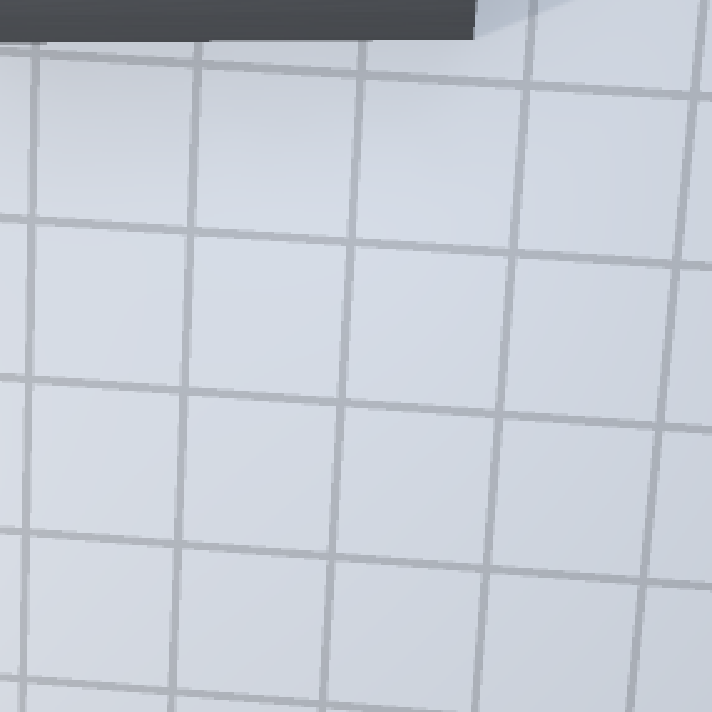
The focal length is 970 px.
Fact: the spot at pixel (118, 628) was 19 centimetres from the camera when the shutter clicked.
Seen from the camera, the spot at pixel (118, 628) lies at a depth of 19 centimetres.
